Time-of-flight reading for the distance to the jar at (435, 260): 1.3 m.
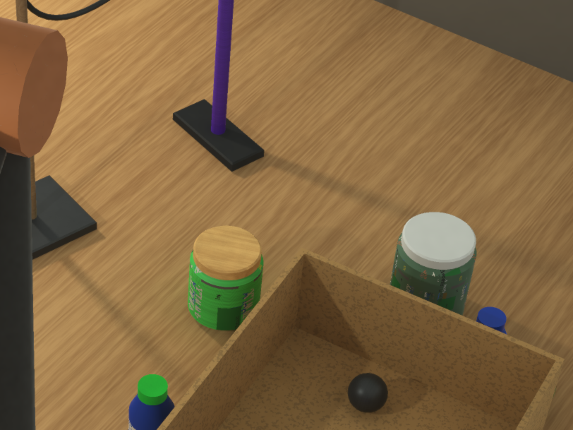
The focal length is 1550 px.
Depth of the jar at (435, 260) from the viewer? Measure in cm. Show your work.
Distance = 130.0 cm (from the question)
Answer: 130.0 cm
